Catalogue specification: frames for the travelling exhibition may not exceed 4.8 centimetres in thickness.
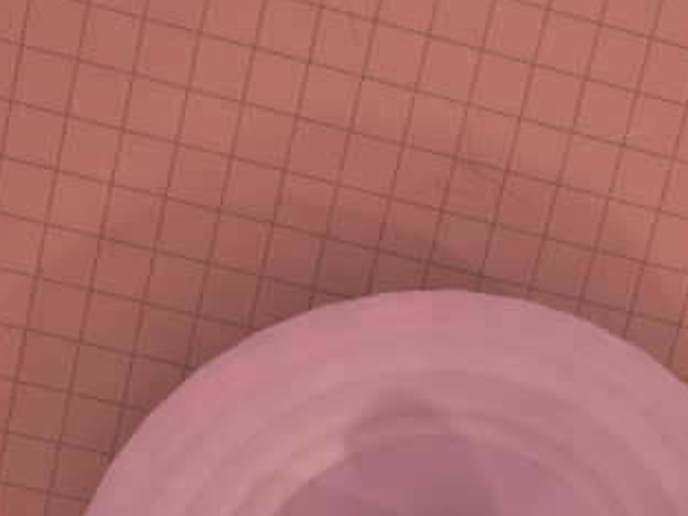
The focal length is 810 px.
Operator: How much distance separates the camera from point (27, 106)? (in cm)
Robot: Close to 21.6 centimetres.
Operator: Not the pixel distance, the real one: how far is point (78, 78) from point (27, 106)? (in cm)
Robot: About 1.5 centimetres, straight-line.
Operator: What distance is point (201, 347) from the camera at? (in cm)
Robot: I'd estimate 21.5 centimetres.
